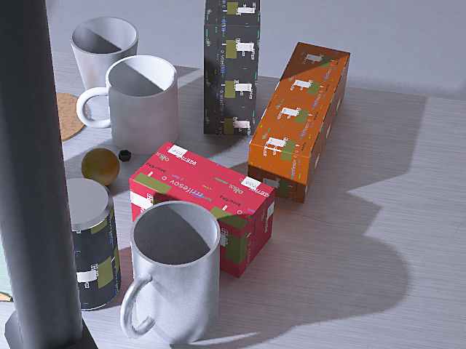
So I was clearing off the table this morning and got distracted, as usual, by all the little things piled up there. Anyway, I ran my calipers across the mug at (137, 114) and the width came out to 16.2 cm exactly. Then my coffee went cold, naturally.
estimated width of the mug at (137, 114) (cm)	16.2
